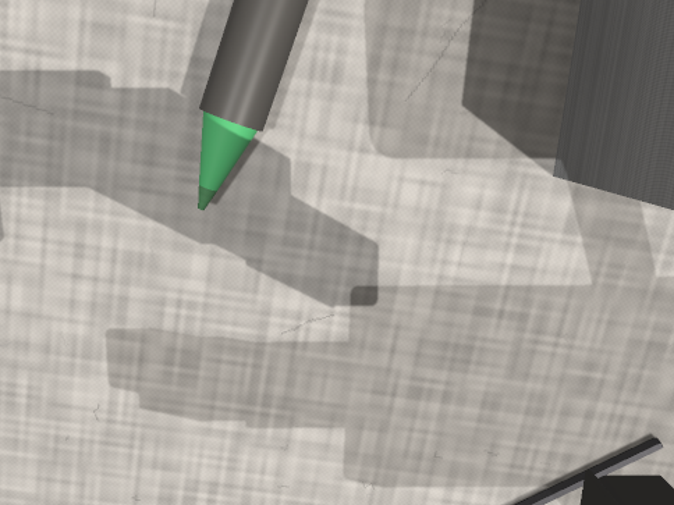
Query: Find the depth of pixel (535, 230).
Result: 0.18 meters
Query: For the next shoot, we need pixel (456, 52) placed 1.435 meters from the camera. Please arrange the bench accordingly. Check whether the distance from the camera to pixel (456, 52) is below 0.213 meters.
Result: Yes
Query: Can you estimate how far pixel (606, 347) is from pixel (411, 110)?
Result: 0.088 meters
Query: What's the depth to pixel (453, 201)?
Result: 0.176 meters
